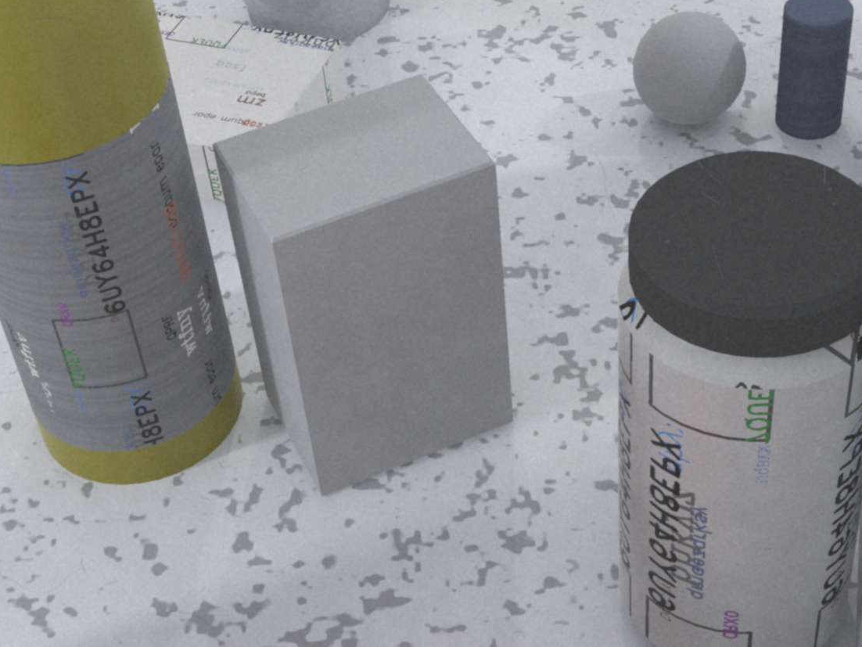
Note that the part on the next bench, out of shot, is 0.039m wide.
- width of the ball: 0.039m.
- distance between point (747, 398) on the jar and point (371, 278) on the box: 0.121m.
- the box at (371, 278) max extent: 0.109m.
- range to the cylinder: 0.555m.
